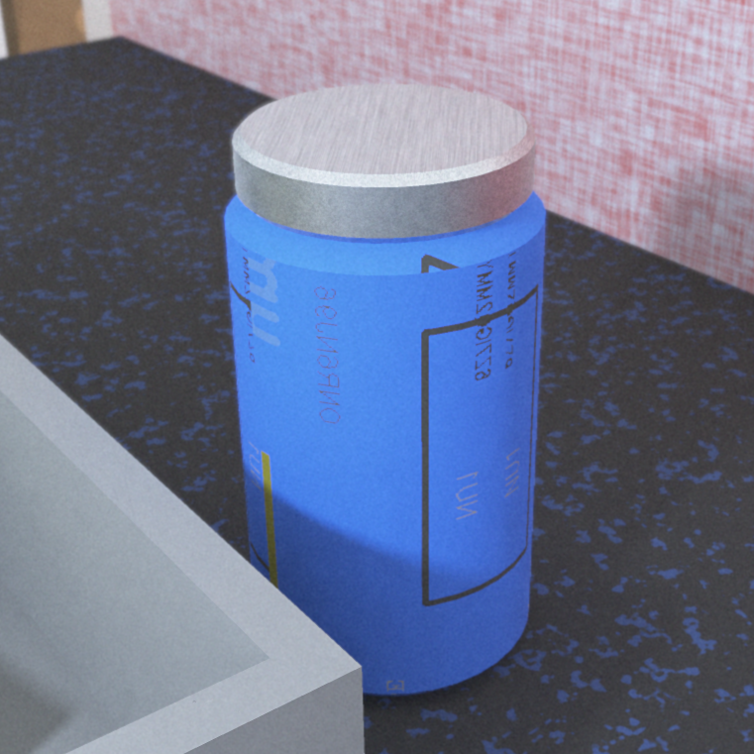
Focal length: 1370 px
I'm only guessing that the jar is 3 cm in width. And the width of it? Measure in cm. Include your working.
Distance from the camera ≈ 31.6 cm
Opposite edges: (238, 400), (538, 378)
Size in pixels = √((538 − 238)² + (400 − 378)²) = 301 px
Physical size = distance from the camera × size in pixels / focal length = 31.6 × 301 / 1370 = 6.9 cm
